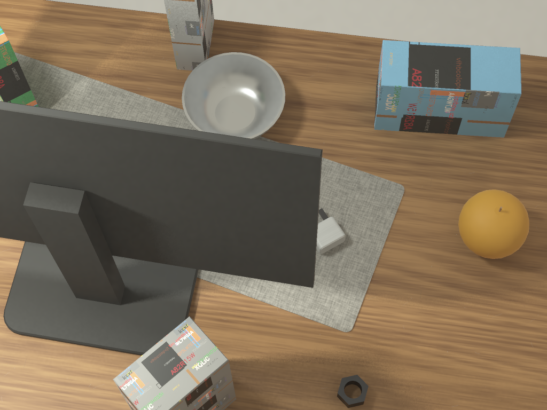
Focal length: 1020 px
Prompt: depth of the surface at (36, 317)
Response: About 48.3 inches.

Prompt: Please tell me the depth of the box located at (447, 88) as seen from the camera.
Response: Looks like 48.6 inches.

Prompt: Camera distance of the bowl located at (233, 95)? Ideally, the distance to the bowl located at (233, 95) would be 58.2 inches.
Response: Roughly 53.5 inches from the viewpoint.

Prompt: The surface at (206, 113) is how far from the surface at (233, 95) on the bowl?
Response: roughly 1.8 inches

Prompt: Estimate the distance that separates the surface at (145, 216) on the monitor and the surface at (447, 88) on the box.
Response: Somewhere around 16.7 inches.

